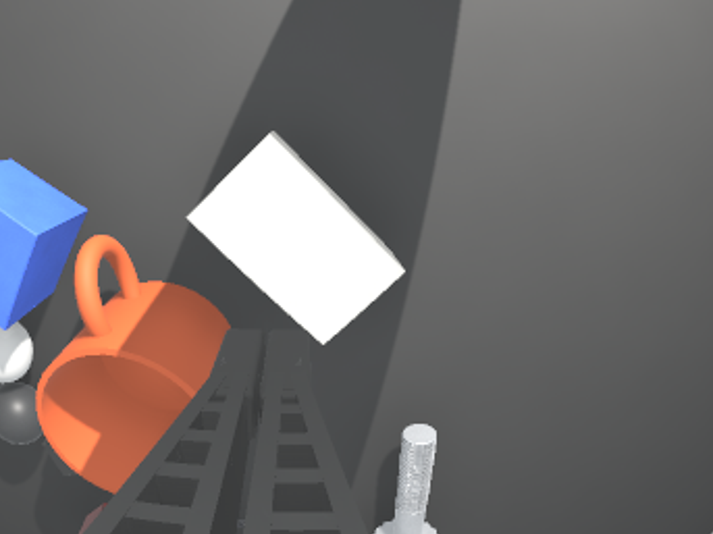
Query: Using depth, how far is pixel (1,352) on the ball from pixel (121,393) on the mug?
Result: Around 7.4 cm.
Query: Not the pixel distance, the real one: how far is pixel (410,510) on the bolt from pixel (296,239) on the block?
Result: 18.8 cm or so.
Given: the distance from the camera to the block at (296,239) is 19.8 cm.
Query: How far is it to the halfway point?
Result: Going by the figure you gave, it's 9.9 cm.
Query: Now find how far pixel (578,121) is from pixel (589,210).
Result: Straight line: 5.3 cm.
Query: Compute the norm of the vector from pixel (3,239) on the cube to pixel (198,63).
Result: Straight line: 12.4 cm.
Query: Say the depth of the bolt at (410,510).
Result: 26.6 cm.
